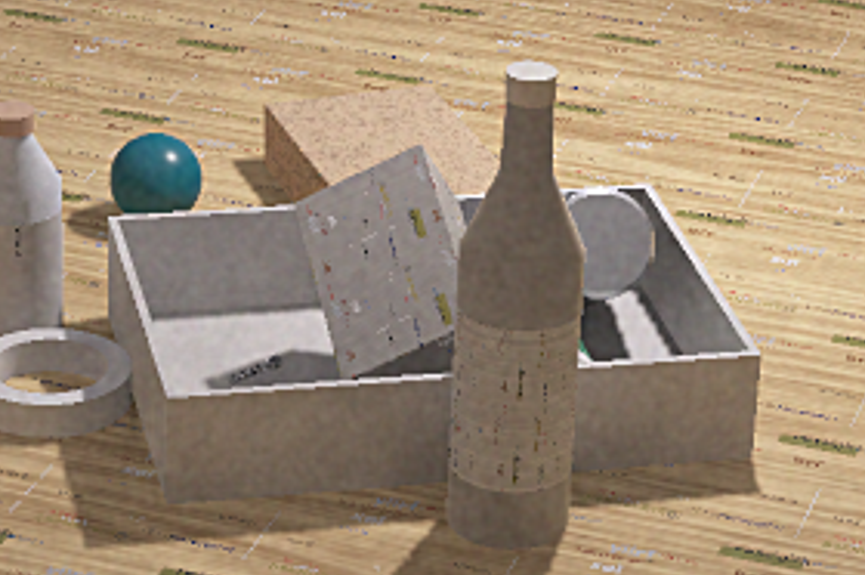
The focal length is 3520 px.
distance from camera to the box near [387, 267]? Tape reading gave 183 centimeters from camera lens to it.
183 centimeters.
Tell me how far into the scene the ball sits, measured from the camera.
203 centimeters.
